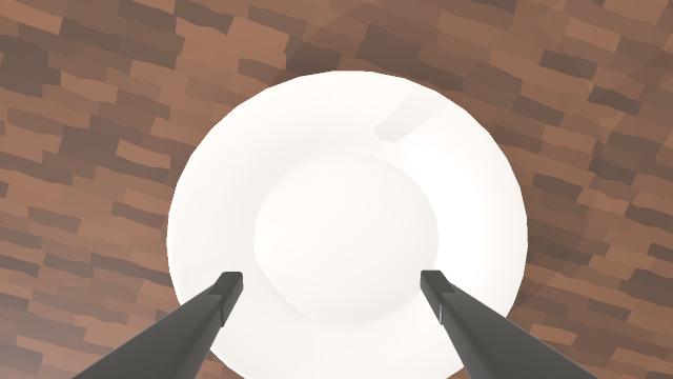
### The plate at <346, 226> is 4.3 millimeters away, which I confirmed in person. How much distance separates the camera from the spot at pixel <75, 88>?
about 184 millimeters

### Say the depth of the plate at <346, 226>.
Roughly 198 millimeters. The 4.3 millimeters figure must have the wrong number or unit.

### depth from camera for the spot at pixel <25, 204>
about 198 millimeters

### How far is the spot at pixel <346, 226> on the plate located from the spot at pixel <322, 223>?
about 14 millimeters

